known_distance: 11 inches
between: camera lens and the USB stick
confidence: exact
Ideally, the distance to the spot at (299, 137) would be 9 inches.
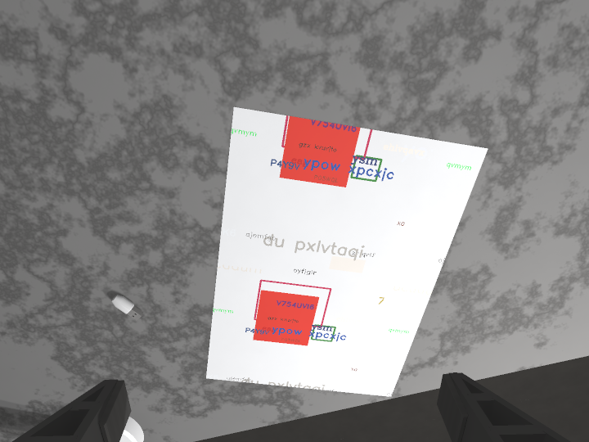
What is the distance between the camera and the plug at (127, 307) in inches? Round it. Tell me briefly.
About 16 inches from the camera.

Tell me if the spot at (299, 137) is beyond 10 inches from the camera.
Yes

